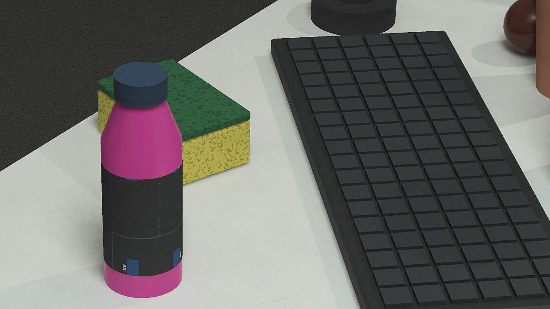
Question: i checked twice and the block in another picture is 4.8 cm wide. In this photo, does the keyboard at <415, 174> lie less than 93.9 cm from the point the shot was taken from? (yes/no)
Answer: no

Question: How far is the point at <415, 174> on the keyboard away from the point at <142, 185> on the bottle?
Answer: 21 cm

